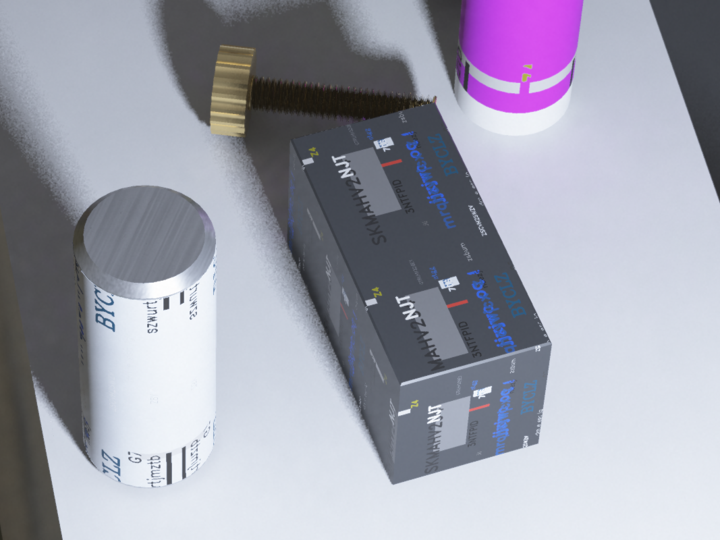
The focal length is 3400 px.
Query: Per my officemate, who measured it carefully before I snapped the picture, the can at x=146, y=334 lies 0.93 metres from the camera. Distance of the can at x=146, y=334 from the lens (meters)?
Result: Depth: 0.93 metres.
